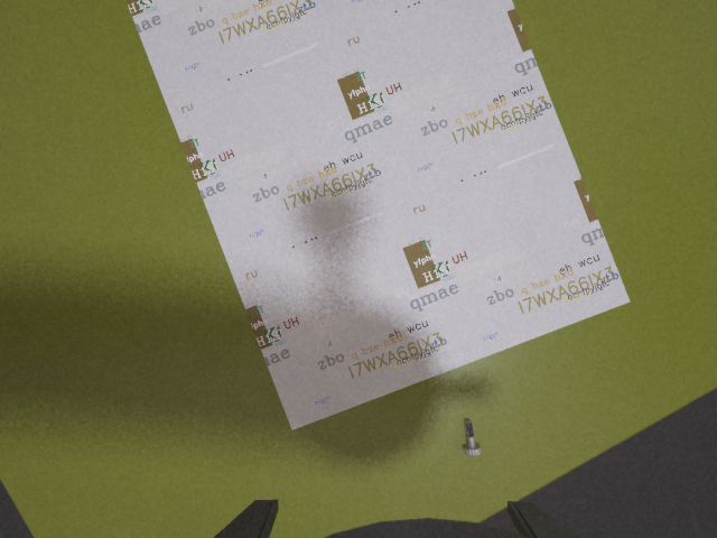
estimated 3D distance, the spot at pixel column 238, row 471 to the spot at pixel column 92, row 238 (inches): 6.4
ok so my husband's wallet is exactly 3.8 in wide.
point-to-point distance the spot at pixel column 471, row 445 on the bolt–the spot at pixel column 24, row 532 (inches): 57.4
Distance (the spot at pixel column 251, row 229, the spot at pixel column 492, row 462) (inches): 7.7
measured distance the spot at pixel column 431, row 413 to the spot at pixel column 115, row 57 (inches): 11.1
